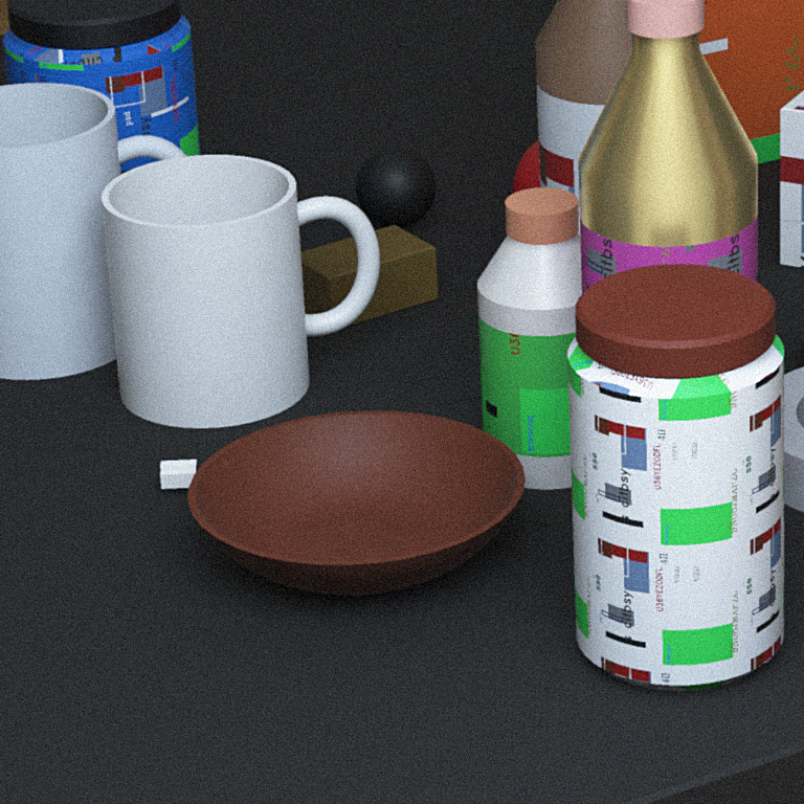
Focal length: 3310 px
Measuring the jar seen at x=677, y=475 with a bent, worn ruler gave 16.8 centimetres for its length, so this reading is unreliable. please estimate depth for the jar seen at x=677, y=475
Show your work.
True span ≈ 15.7 cm
Edge pixels: (675, 264), (675, 690)
Span in the image = 690 - 264 = 426 px
Depth = focal length × true span / span in the image = 3310 × 15.7 / 426 = 122.0 cm
